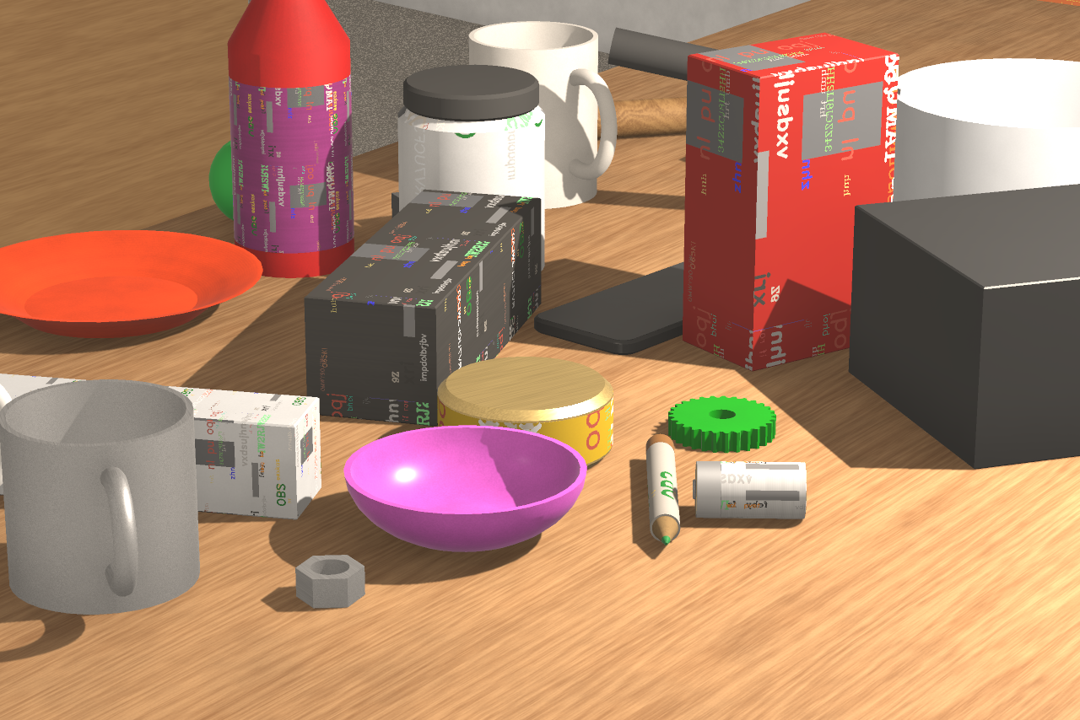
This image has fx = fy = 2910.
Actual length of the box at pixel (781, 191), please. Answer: Estimated 0.17 m.
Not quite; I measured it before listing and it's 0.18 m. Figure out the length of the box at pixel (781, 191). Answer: 0.18 m, as you mentioned.
